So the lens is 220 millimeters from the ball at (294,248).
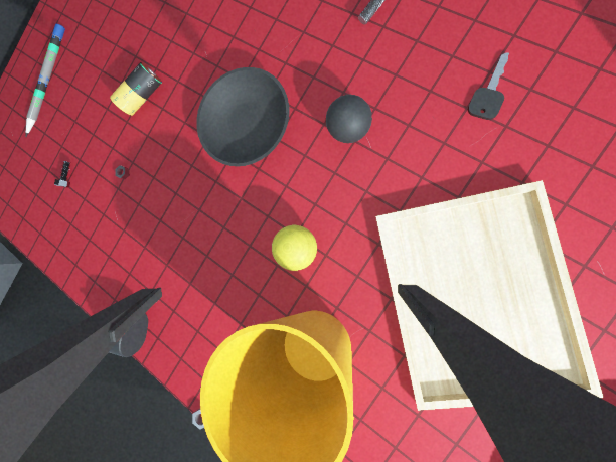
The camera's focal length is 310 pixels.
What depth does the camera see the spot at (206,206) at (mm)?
Roughly 279 millimeters.
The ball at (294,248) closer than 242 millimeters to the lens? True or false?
True.
